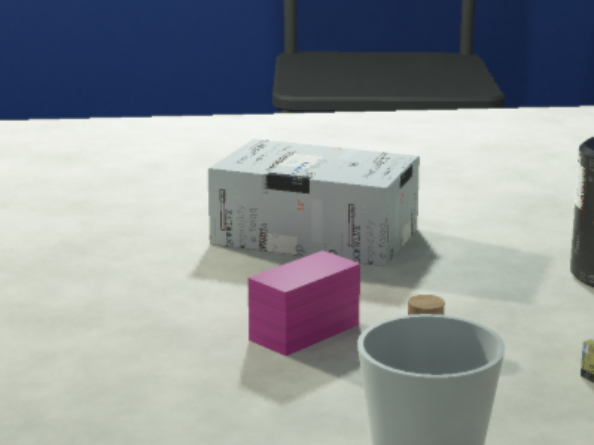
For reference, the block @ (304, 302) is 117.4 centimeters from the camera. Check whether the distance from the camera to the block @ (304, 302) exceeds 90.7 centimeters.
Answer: yes
